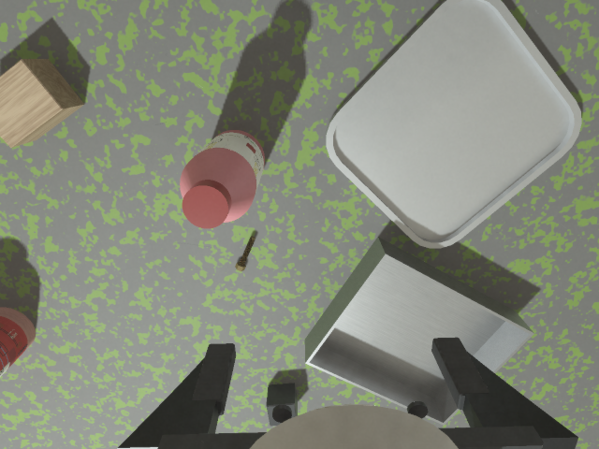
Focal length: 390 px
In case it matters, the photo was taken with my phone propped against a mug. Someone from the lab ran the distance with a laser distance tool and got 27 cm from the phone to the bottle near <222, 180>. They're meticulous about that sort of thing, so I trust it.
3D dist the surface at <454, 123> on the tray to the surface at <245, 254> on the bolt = 24.3 cm
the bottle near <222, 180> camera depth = 27 cm
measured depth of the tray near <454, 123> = 36.6 cm
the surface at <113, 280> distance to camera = 43.5 cm
